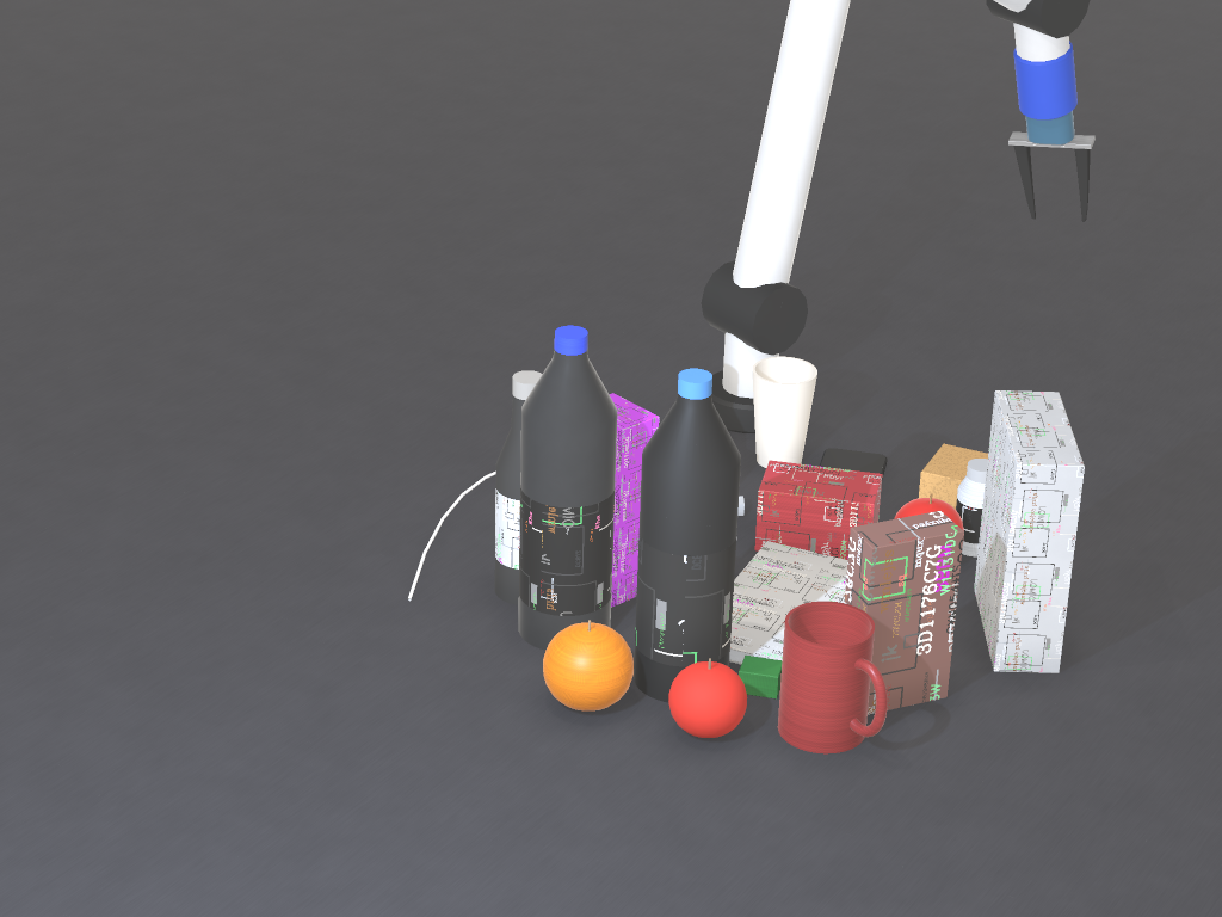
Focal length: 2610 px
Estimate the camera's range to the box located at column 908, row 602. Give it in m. 2.34m
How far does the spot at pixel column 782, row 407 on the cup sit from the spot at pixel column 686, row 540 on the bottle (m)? 0.48m
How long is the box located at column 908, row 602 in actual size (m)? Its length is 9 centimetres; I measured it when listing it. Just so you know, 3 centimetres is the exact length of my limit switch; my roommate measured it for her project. 0.09m
